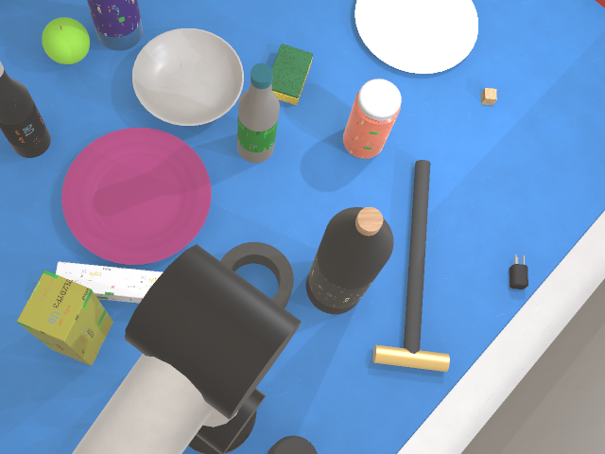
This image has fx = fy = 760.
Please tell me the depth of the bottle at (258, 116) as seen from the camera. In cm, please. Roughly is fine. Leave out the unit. 108
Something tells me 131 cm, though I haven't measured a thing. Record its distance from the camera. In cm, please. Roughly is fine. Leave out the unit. 108
